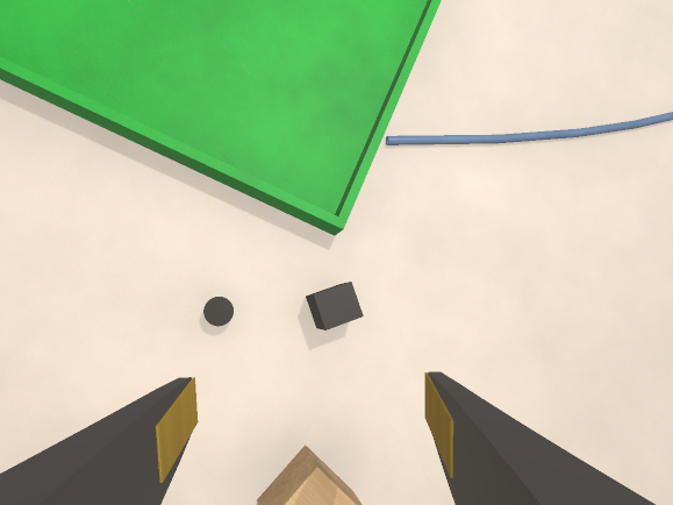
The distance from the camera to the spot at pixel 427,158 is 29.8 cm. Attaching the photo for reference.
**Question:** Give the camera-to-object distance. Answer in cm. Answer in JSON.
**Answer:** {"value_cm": 29.8}

